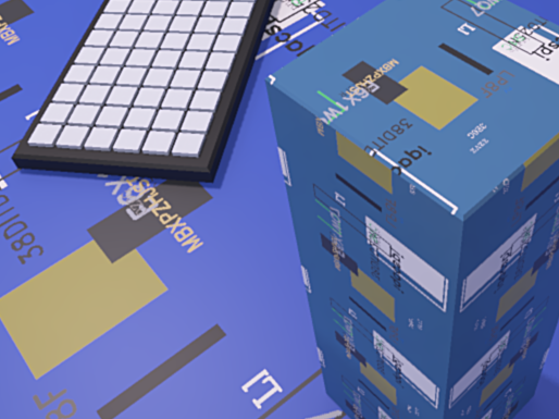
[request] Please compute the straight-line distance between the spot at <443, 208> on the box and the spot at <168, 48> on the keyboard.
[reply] I'd say 38 centimeters.
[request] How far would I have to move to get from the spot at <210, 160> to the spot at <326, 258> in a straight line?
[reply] The distance is about 21 centimeters.
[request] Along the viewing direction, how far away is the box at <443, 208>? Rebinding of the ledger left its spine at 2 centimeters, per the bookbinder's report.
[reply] It's roughly 16 centimeters from the lens.
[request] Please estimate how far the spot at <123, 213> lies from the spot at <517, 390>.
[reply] It's about 25 centimeters.
